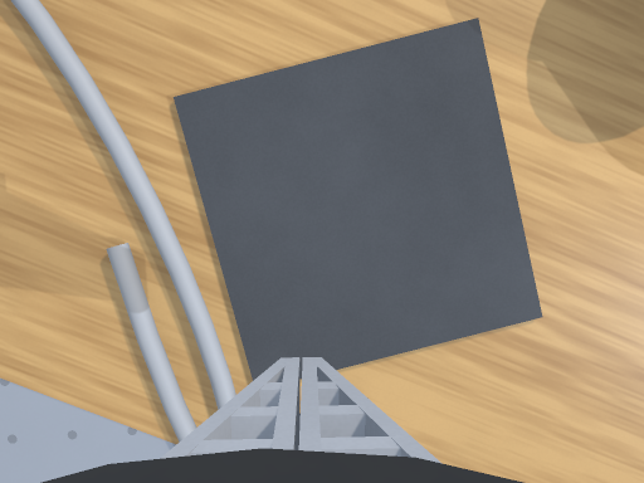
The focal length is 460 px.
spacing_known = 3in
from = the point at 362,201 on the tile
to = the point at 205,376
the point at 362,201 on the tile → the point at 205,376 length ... 3in.
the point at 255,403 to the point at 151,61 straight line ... 4in.
